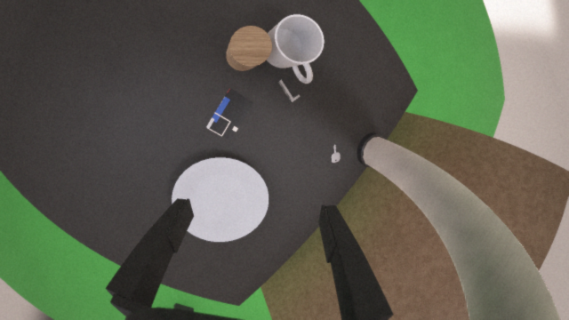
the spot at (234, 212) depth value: 436mm
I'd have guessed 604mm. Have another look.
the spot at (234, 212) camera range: 436mm
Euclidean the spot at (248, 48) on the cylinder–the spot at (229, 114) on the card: 140mm
